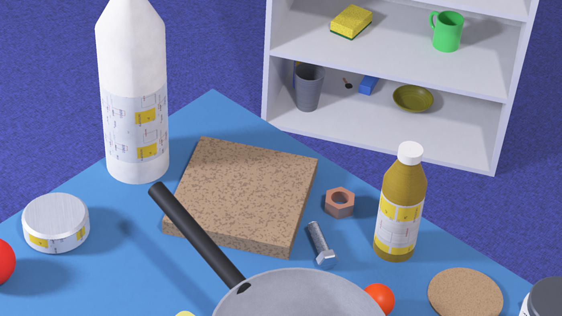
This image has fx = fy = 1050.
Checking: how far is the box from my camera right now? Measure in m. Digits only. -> 1.41
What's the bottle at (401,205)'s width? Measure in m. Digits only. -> 0.05
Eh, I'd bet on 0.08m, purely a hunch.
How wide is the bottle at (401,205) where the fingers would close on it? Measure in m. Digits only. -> 0.05
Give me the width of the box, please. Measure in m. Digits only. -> 0.17
